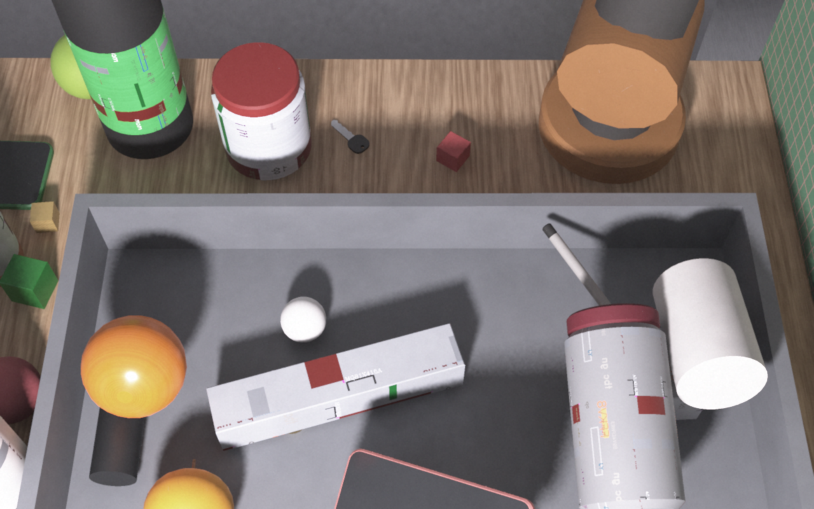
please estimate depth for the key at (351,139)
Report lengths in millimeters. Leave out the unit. 1048
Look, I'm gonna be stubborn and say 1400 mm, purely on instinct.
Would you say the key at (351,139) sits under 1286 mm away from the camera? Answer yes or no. yes
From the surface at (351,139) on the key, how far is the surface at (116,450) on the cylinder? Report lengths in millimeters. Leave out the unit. 383
